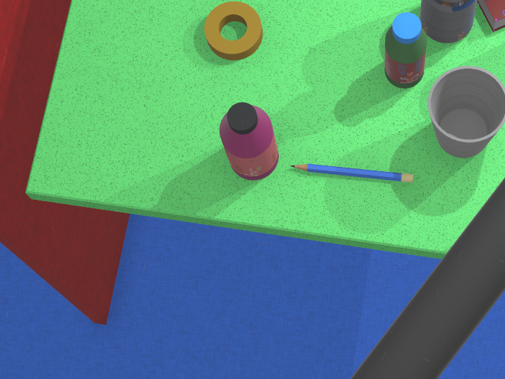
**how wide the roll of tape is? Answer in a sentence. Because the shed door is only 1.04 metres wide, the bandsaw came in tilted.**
The width across the roll of tape works out to 0.06 metres.

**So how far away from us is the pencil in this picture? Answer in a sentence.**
The pencil is at a depth of 1.39 metres.

